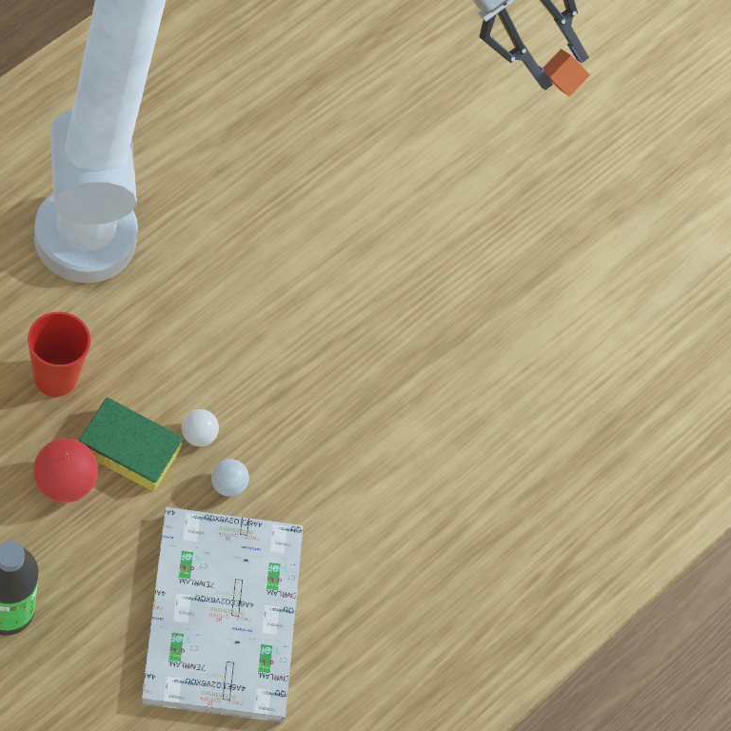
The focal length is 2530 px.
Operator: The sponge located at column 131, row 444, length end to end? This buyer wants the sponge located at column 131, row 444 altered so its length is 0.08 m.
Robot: Around 0.1 m.
